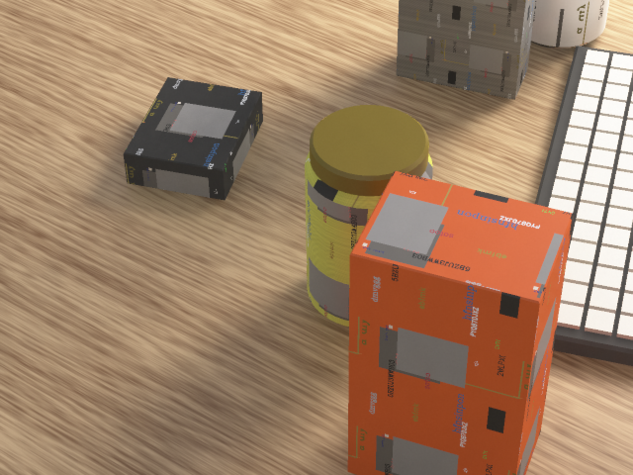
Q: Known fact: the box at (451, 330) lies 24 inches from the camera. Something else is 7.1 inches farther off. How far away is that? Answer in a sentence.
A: That comes to 31.1 inches.
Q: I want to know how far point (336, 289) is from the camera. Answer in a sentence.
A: That's 29.7 inches.
